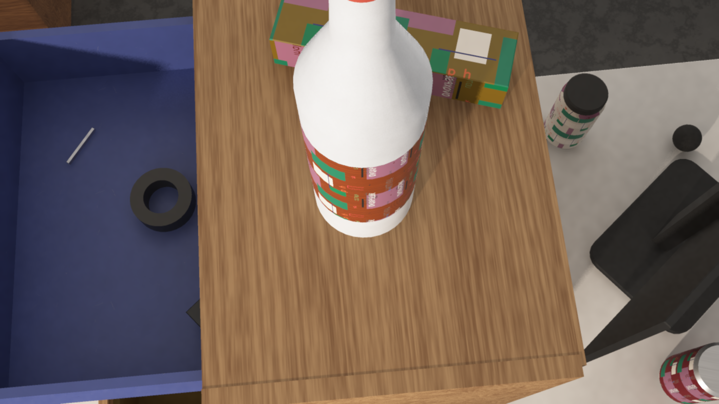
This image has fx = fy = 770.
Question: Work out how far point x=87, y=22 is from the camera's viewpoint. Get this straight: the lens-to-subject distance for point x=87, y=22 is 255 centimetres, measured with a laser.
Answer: The camera is separated from point x=87, y=22 by 255 centimetres.

